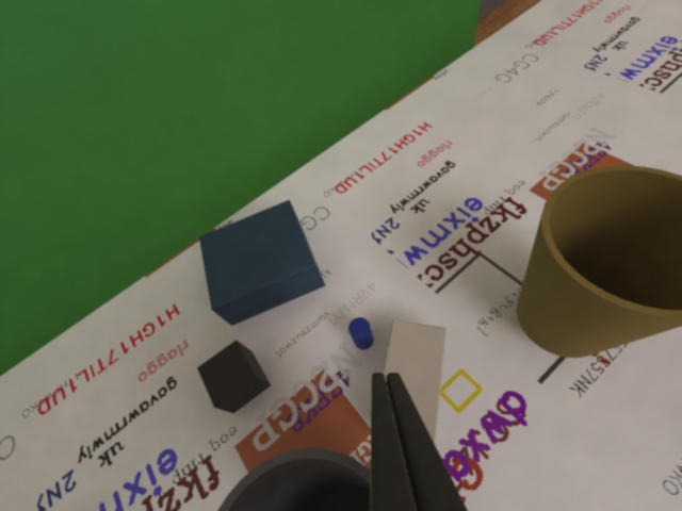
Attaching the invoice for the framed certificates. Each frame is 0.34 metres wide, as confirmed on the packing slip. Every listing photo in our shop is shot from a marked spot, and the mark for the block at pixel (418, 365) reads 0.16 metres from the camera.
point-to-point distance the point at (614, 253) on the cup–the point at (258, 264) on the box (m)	0.18
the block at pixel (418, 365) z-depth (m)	0.16
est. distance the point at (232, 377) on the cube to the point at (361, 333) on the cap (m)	0.07
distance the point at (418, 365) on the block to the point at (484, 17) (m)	2.08
